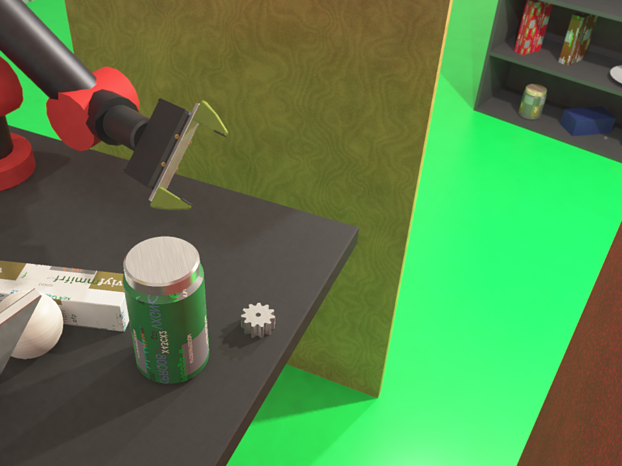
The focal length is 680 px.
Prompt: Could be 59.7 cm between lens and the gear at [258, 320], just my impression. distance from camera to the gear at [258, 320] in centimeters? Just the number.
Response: 69.9

